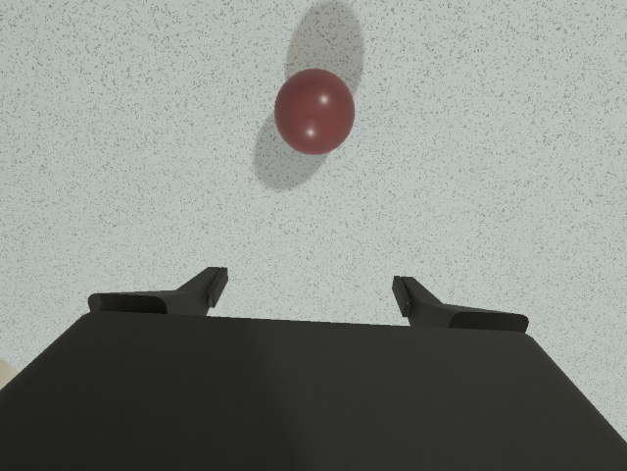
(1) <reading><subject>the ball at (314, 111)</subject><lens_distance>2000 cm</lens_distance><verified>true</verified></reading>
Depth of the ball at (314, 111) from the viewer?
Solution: It looks closer to 19.9 cm, so I'd double-check that 2000 cm.
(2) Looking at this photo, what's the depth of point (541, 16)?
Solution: Somewhere near 22.3 cm.
